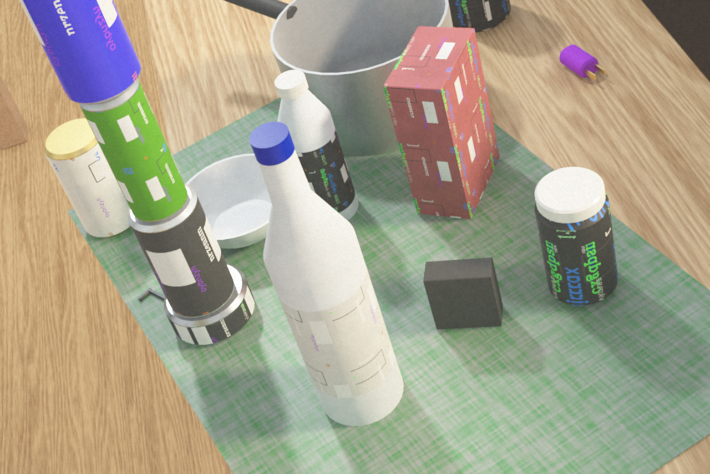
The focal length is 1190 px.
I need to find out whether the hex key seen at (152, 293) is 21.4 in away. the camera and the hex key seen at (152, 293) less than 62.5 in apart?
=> Yes
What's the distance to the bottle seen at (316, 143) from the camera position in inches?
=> About 46 in
